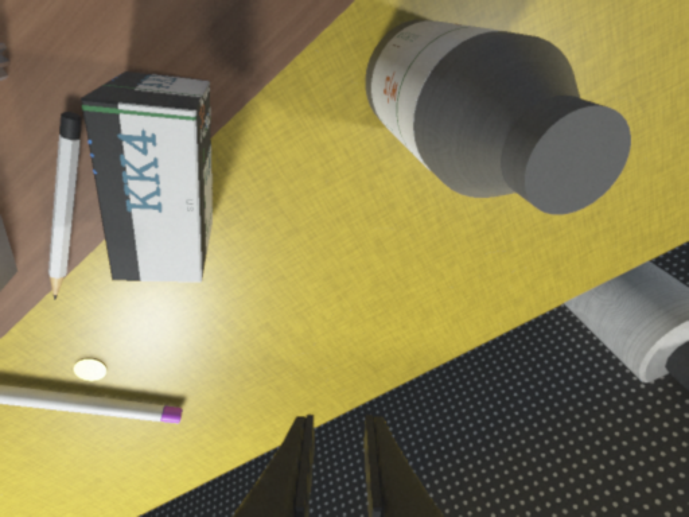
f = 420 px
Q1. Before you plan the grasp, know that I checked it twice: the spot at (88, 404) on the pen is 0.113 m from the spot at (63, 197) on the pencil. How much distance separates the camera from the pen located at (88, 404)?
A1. About 0.208 m

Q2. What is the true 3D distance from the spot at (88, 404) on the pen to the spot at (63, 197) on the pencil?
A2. 0.113 m

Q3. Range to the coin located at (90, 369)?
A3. About 0.206 m

